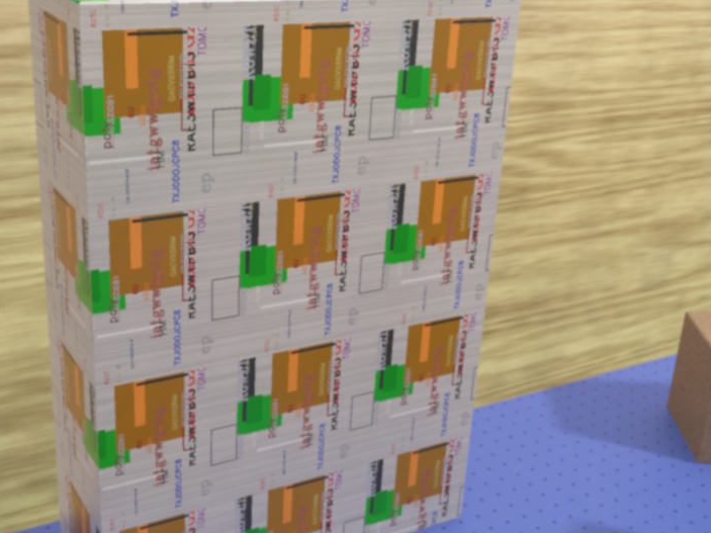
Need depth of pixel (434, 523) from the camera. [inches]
18 inches.
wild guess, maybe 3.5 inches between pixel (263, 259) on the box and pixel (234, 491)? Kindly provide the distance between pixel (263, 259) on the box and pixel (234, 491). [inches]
3.7 inches.
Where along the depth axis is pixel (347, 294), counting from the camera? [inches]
15.3 inches.
